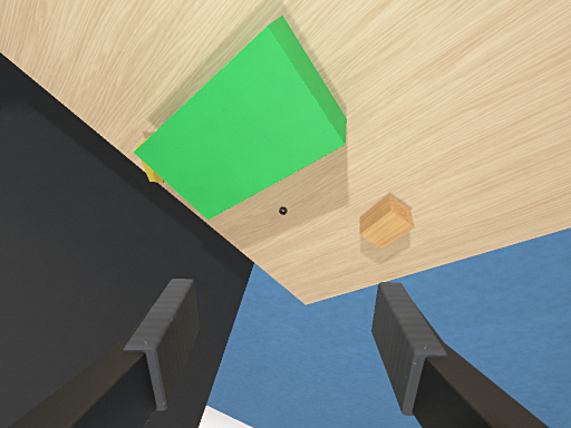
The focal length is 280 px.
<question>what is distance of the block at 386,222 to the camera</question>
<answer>about 0.424 meters</answer>
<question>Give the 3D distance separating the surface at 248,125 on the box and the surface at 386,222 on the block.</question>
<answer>about 0.246 meters</answer>
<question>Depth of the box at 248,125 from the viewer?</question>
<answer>about 0.323 meters</answer>
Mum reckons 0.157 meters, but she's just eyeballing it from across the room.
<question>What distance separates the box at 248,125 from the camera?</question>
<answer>about 0.323 meters</answer>
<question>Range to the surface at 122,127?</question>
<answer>about 0.447 meters</answer>
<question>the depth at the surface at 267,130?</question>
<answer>about 0.324 meters</answer>
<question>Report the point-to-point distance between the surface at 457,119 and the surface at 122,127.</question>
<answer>about 0.481 meters</answer>
